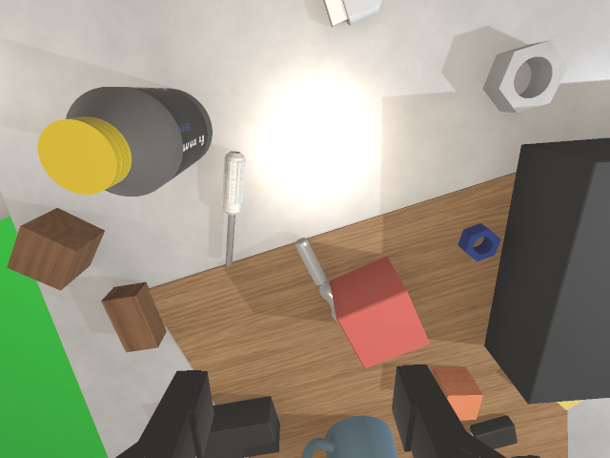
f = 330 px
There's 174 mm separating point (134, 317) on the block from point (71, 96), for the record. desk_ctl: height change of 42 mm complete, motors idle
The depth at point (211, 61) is 222 mm.
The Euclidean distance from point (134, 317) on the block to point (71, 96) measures 174 mm.
